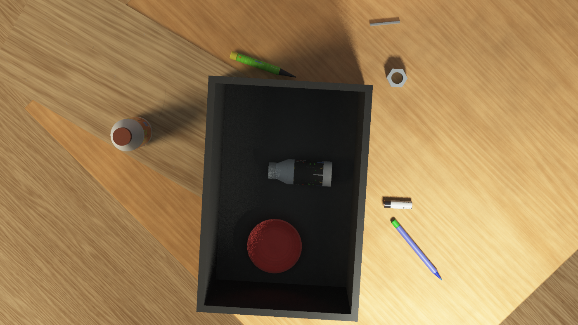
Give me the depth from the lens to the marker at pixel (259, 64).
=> roughly 1.82 metres
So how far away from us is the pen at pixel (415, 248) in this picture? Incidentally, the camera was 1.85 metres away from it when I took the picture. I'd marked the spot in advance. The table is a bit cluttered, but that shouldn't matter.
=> 1.85 metres
